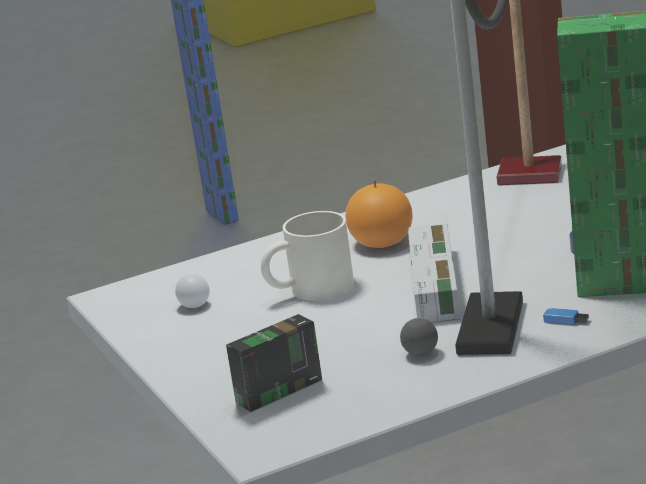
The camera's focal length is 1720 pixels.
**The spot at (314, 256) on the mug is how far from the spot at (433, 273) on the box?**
approx. 14 centimetres

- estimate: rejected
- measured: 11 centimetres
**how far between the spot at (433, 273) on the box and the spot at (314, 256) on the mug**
11 centimetres

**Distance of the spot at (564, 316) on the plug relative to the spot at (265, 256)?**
approx. 28 centimetres

